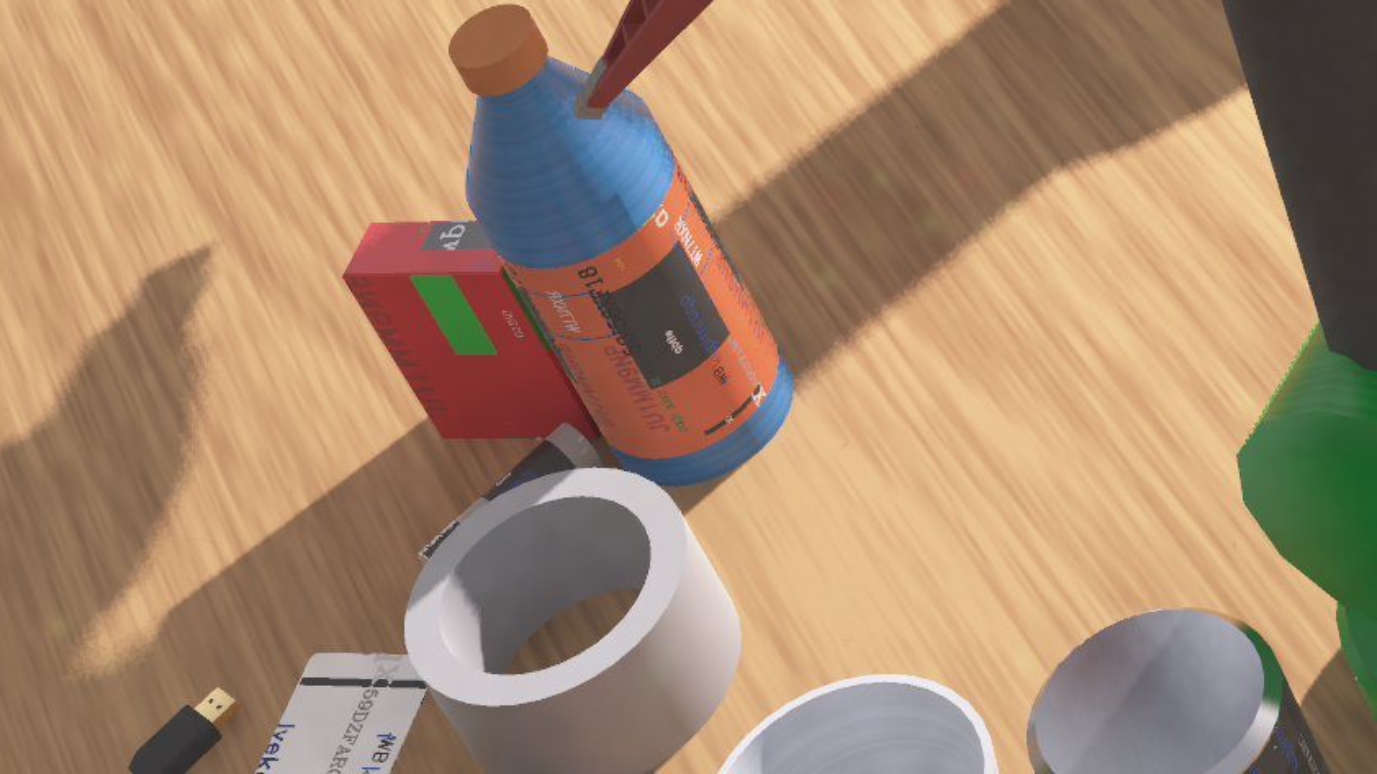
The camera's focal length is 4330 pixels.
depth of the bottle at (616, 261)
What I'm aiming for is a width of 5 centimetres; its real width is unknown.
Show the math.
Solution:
Actual size ≈ 6.7 cm
Edges: (518, 289), (693, 193)
Apparent size = √((693 - 518)² + (289 - 193)²) = 200 px
Distance from the camera = focal length · actual size / apparent size = 4330 · 6.7 / 200 = 145.1 cm
